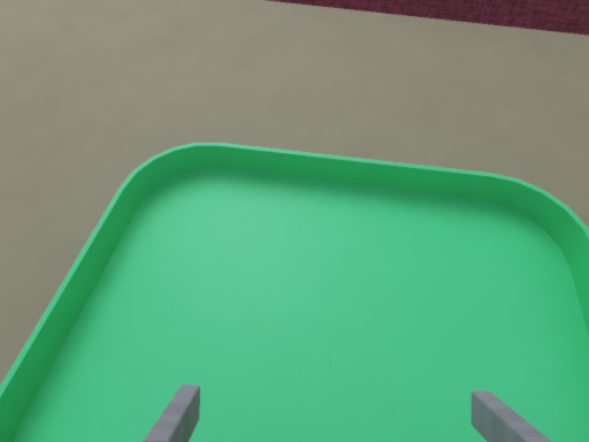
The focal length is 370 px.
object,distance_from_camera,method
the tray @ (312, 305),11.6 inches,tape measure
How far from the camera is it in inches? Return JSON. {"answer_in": 11.6}
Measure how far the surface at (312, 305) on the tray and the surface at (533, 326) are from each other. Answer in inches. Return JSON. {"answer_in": 6.6}
